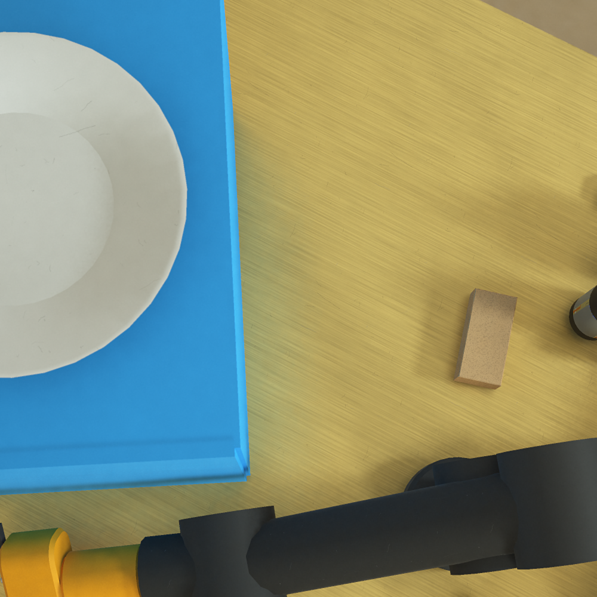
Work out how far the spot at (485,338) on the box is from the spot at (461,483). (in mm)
approx. 239 millimetres
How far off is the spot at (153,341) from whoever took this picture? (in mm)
approx. 684 millimetres
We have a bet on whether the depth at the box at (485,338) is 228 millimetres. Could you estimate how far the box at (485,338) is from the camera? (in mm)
approx. 1056 millimetres
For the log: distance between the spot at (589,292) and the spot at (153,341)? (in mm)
approx. 497 millimetres
